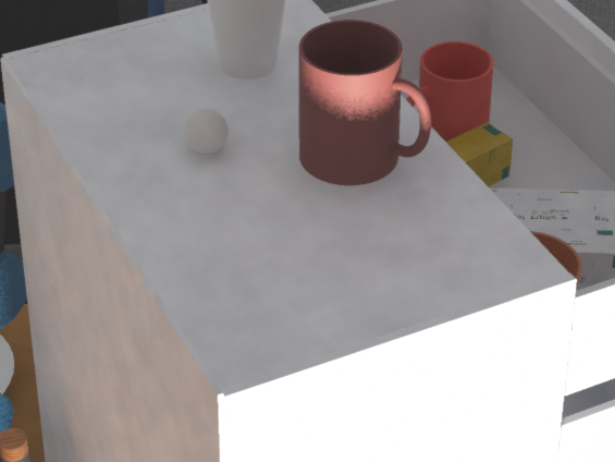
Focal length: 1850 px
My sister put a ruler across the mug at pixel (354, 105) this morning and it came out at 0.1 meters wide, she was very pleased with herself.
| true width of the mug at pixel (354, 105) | 0.1 meters |
